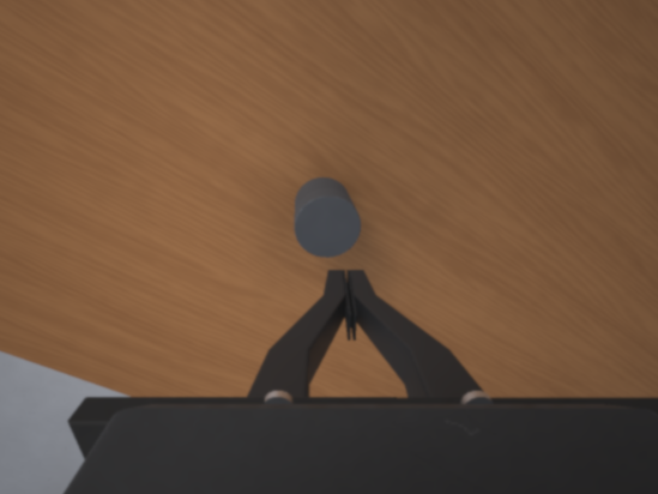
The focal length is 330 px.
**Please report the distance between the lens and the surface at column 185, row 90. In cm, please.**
14.7 cm

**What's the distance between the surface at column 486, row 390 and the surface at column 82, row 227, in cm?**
28.7 cm

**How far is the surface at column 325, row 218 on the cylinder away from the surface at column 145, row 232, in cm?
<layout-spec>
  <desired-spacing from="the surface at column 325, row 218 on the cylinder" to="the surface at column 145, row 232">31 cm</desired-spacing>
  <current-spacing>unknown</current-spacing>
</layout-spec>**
10.1 cm

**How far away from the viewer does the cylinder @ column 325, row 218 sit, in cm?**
14.6 cm

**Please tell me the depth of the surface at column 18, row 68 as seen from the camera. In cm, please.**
13.7 cm

